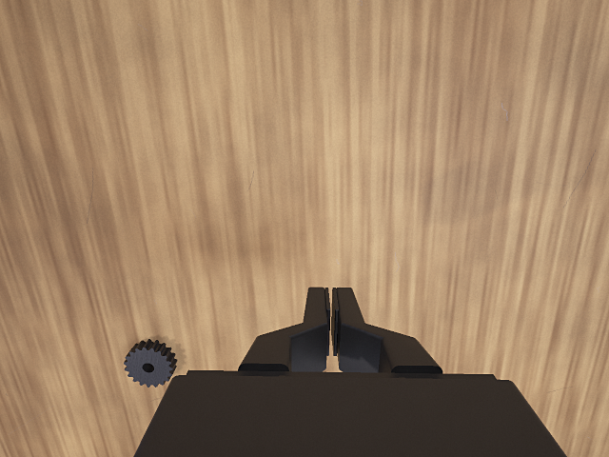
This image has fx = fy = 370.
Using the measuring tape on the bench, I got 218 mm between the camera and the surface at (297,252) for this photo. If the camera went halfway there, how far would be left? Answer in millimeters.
109 mm
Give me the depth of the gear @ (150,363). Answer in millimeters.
236 mm
